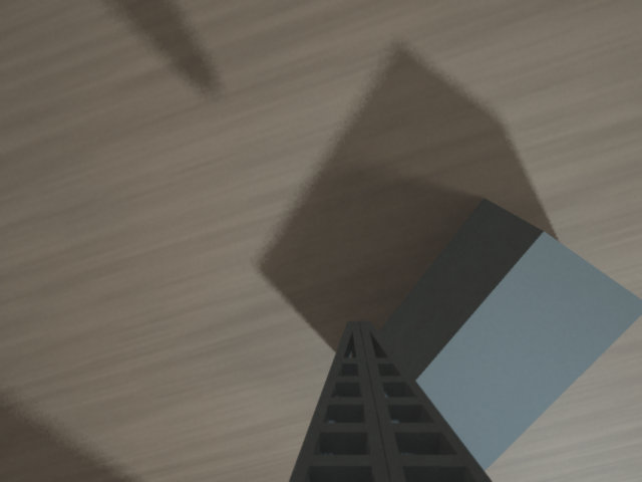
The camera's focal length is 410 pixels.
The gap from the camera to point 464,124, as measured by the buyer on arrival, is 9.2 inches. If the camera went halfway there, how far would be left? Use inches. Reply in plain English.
That would be 4.6 inches.

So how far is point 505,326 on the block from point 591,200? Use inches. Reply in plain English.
Straight line: 4.5 inches.

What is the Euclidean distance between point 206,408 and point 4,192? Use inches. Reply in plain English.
7.6 inches

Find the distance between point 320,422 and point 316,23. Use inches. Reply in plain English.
7.8 inches

